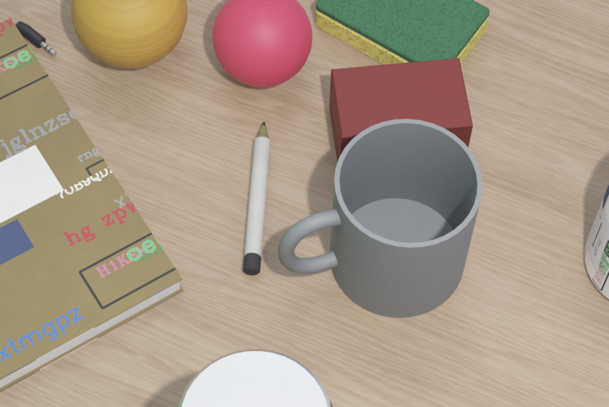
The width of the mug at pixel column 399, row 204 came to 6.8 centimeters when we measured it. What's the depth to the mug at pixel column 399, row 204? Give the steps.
Physical span = 6.8 cm (your figure)
Opposite edges: (334, 182), (468, 251)
Apparent span = √((468 − 334)² + (251 − 182)²) = 151 px
Focal length ≈ 1490 px
Distance from the camera = focal length × physical span / apparent span = 1490 × 6.8 / 151 = 67.1 cm
